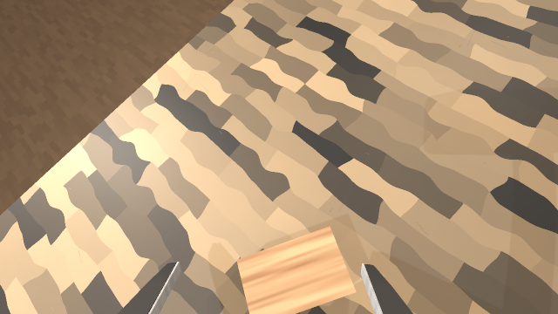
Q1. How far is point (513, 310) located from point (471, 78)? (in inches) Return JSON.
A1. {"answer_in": 5.5}

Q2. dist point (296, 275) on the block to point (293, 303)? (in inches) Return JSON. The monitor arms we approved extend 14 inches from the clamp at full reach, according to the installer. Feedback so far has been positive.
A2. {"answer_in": 0.5}

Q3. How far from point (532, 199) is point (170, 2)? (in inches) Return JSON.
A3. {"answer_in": 83.6}

